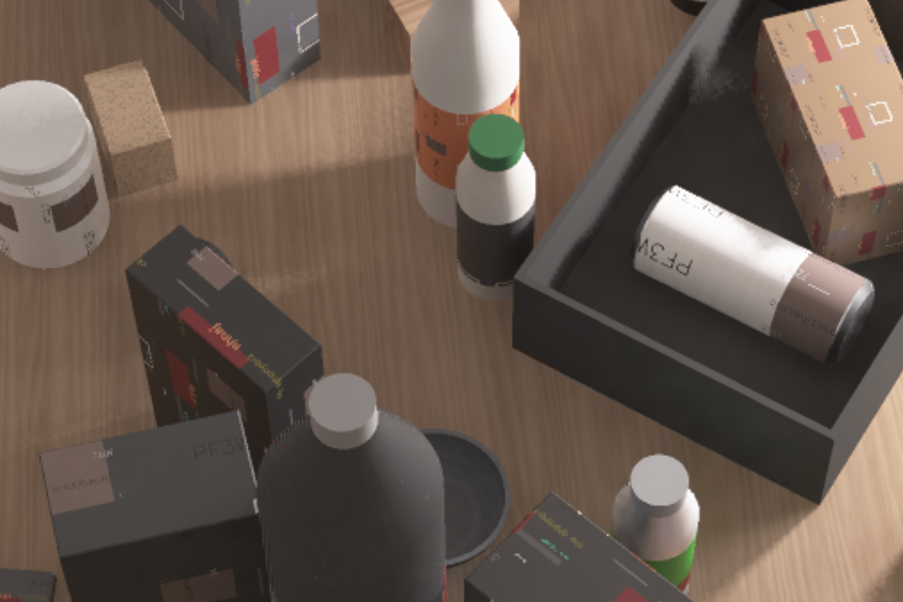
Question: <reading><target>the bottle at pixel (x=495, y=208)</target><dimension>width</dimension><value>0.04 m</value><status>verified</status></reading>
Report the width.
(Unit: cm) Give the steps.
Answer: True span = 4.0 cm (given)
So the width is 4.0 cm.
